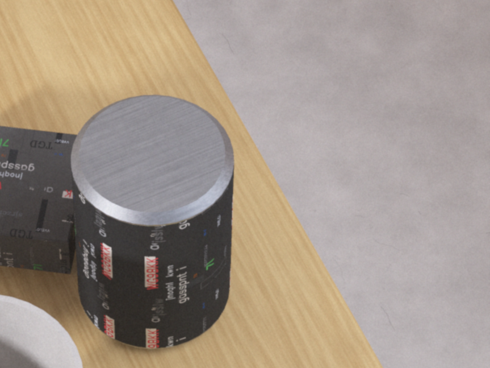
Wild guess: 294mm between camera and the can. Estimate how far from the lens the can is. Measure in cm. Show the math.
Real size ≈ 7.2 cm
Edge pixels: (74, 222), (231, 222)
Size in the image = 231 - 74 = 157 px
Focal length ≈ 2370 px
Depth = focal length · real size / size in the image = 2370 · 7.2 / 157 = 108.7 cm
